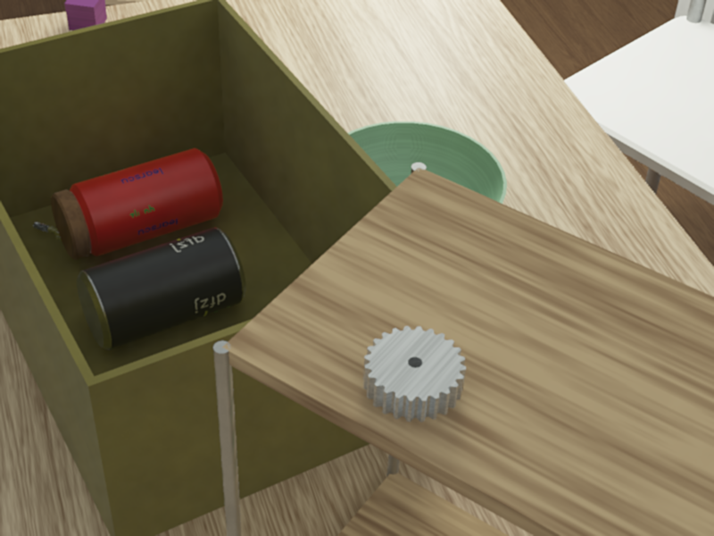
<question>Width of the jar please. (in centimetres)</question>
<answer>6.3 centimeters</answer>
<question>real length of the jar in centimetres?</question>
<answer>14.4 centimeters</answer>
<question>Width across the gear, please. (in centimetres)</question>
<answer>4.6 centimeters</answer>
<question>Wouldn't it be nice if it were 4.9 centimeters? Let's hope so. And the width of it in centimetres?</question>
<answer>4.6 centimeters</answer>
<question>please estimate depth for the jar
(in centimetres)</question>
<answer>100 centimeters</answer>
